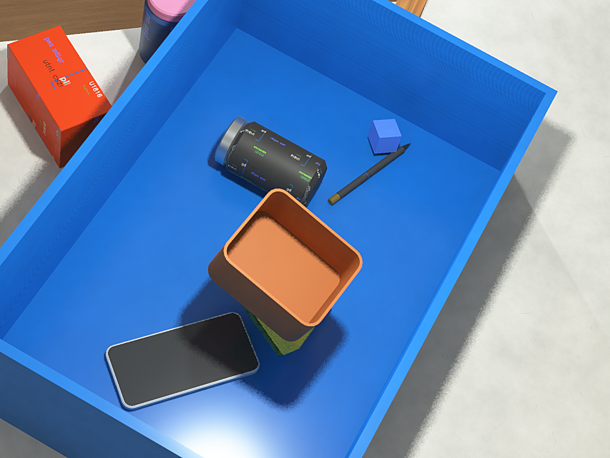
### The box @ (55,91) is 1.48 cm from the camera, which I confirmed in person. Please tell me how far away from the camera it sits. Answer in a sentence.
About 1.48 m, going by the photo. Is 1.48 cm a typo?

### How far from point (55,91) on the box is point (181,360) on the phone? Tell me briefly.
roughly 0.34 m

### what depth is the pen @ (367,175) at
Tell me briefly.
Approximately 1.58 m.

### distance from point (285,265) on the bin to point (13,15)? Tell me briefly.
Estimated: 1.44 m.

